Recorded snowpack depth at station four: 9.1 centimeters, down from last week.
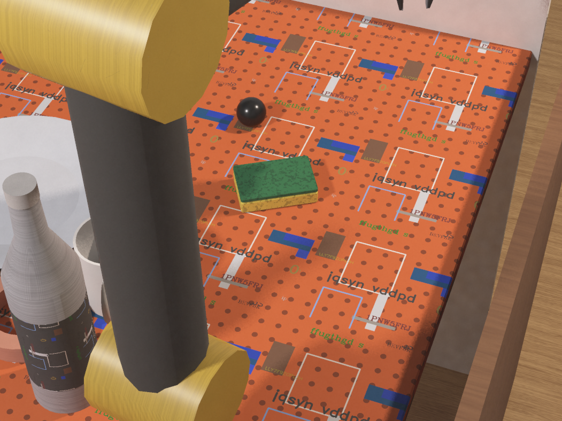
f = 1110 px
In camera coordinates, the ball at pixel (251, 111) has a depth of 145.2 centimeters.
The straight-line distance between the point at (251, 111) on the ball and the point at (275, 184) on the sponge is 13 centimeters.
